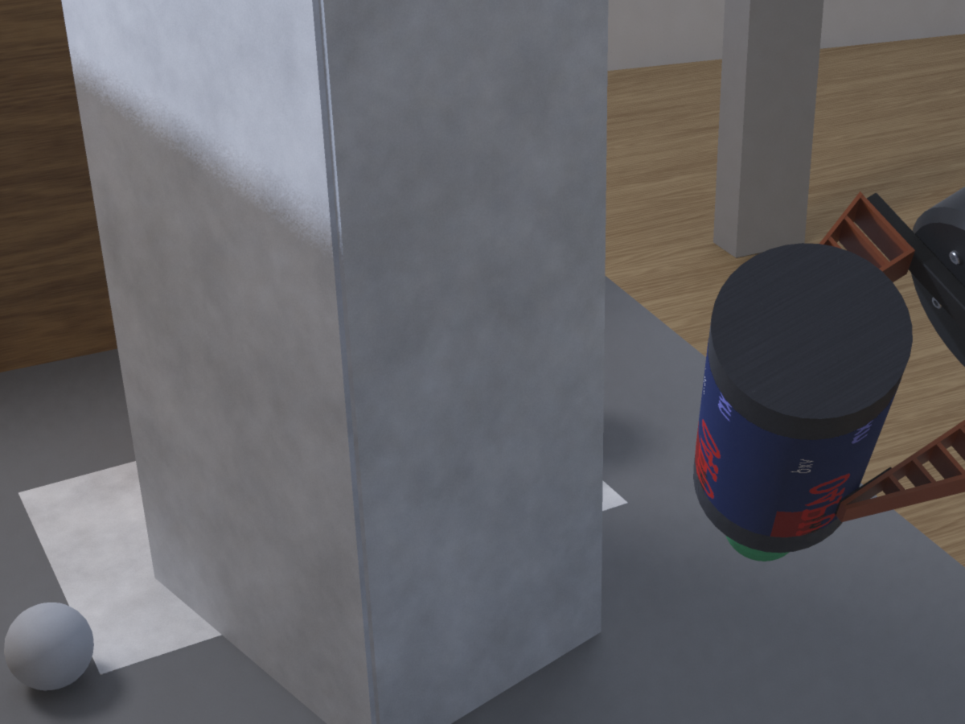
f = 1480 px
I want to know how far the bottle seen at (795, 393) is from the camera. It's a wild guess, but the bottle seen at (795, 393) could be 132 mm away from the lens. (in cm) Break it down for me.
Real size ~ 5.6 cm
Opposite edges: (705, 368), (878, 435)
Apparent size = sqrt((878 - 705)**2 + (435 - 368)**2) = 186 px
Distance from the camera = focal length * real size / apparent size = 1480 * 5.6 / 186 = 44.6 cm
